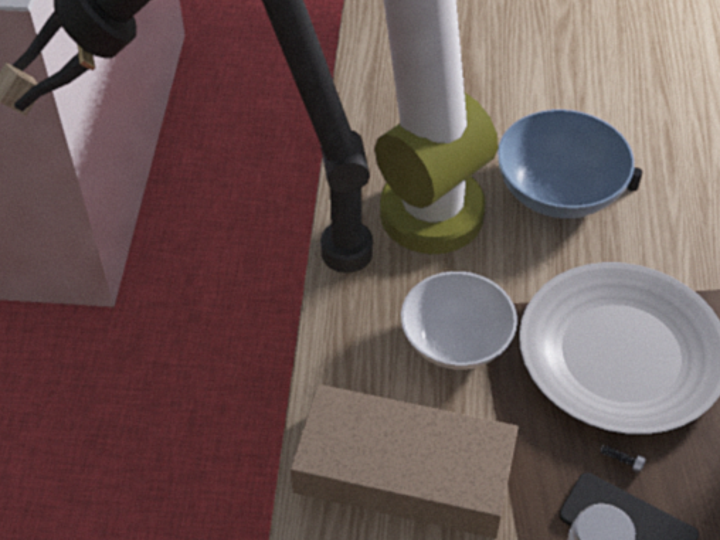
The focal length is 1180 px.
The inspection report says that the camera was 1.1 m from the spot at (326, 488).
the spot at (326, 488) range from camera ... 1.1 m
